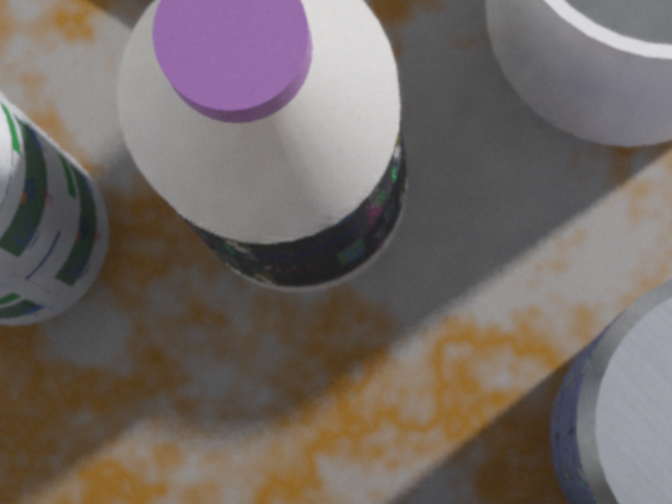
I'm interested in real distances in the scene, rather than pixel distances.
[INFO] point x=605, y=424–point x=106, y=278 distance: 0.179 metres
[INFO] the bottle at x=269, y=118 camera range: 0.393 metres
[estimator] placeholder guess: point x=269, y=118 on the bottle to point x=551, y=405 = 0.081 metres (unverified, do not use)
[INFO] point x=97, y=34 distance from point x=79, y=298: 0.077 metres
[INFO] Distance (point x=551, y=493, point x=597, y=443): 0.111 metres
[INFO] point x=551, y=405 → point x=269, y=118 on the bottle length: 0.184 metres
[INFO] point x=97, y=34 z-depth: 0.565 metres
